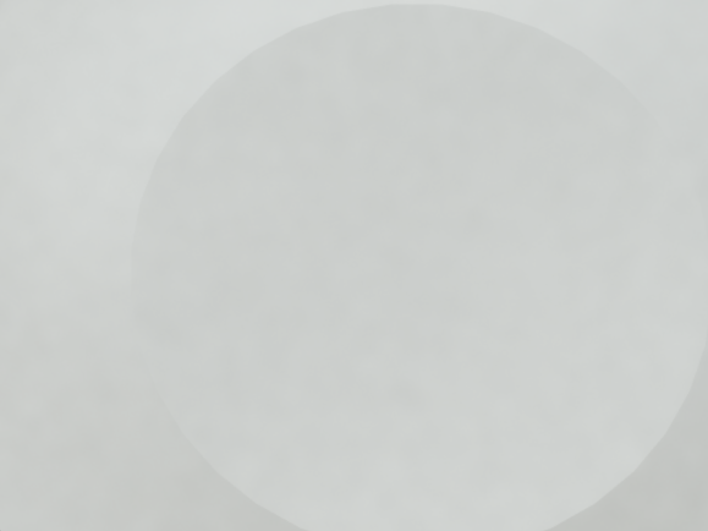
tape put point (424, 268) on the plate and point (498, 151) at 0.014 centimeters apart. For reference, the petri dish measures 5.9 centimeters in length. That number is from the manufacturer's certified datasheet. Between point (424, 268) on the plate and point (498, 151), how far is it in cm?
I think there's been a mix-up: it looks like 3.9 centimeters, not 0.014 centimeters.
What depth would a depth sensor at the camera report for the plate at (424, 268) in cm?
115.8 centimeters
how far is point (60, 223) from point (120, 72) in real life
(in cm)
4.5 centimeters
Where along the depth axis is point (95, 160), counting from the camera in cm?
116 centimeters
